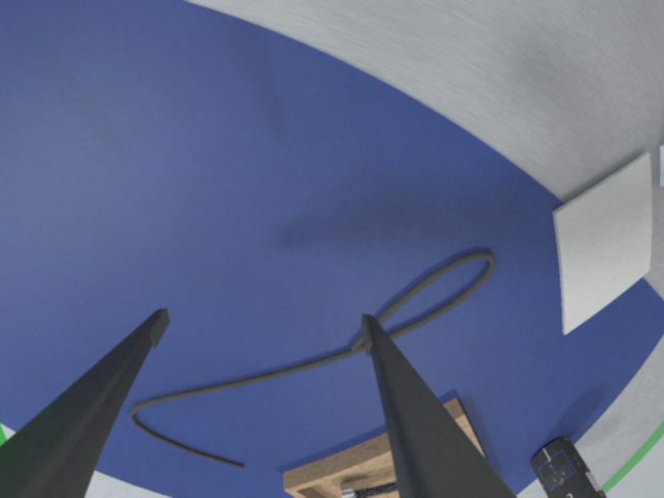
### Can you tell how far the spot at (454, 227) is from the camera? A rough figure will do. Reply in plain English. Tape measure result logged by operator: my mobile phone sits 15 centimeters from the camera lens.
The depth at the spot at (454, 227) is 18 centimeters.

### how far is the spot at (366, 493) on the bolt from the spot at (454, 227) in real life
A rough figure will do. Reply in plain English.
The distance from the spot at (366, 493) on the bolt to the spot at (454, 227) is 22 centimeters.

